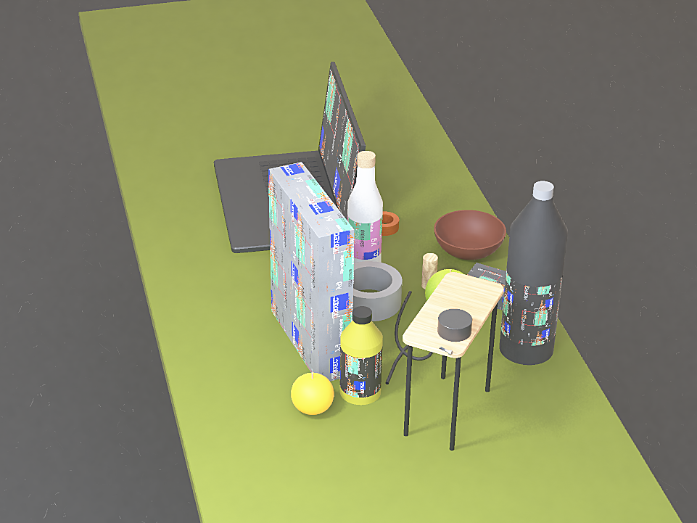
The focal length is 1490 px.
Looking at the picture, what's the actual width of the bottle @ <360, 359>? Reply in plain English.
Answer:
Edge to edge, the bottle @ <360, 359> spans 0.06m.
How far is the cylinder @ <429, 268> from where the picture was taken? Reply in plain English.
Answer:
In camera coordinates, the cylinder @ <429, 268> has a depth of 2.55m.
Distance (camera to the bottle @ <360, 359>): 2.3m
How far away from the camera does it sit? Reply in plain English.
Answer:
Along the camera's viewing axis, the bottle @ <360, 359> is 2.3m out.
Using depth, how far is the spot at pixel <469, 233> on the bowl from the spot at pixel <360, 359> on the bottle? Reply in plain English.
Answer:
The straight-line distance between the spot at pixel <469, 233> on the bowl and the spot at pixel <360, 359> on the bottle is 0.52m.
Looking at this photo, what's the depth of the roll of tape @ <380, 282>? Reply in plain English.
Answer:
The depth of the roll of tape @ <380, 282> is 2.59m.
